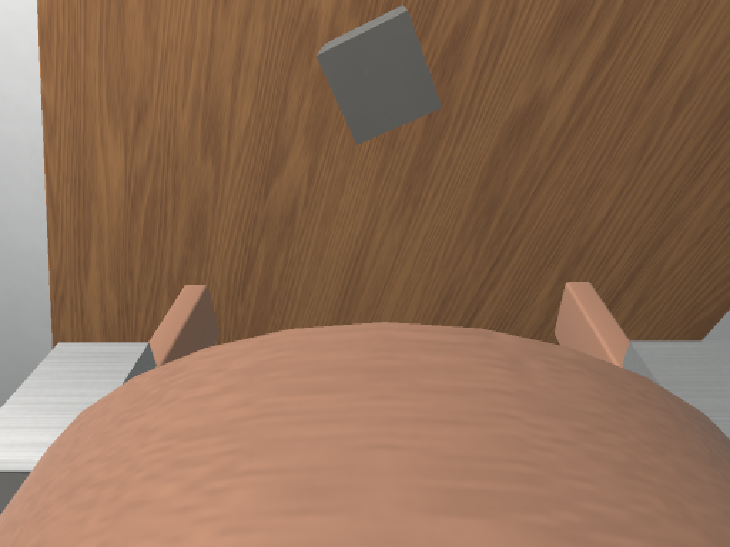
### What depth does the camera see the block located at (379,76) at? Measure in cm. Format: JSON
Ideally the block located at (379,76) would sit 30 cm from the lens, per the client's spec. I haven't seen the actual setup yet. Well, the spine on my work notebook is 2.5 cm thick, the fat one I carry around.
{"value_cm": 28.6}

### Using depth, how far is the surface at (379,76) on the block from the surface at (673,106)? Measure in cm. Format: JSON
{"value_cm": 22.2}

